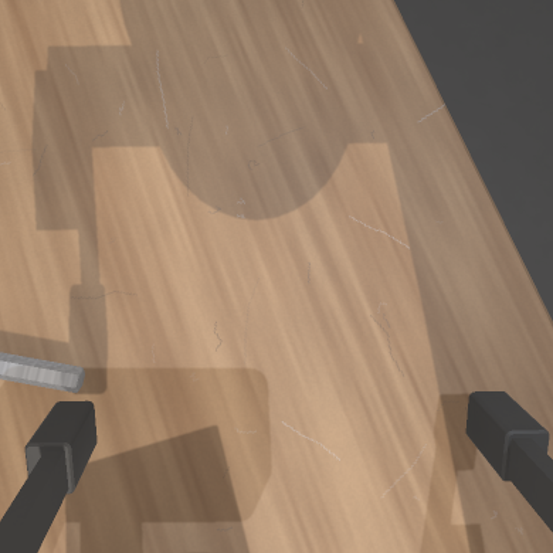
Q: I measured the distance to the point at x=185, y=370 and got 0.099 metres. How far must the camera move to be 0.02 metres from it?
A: 0.079 metres
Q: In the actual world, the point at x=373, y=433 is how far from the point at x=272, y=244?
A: 0.044 metres
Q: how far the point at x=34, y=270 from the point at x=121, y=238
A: 0.02 metres
